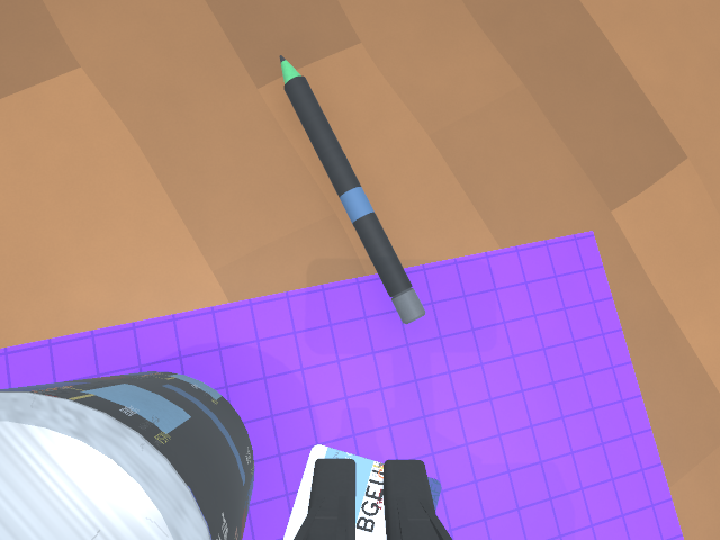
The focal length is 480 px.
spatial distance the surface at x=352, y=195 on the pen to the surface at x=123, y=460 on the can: 13.7 cm
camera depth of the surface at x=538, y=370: 20.6 cm
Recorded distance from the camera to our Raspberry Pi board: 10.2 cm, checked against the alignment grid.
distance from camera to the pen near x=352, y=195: 19.5 cm
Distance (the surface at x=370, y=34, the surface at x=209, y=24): 7.1 cm
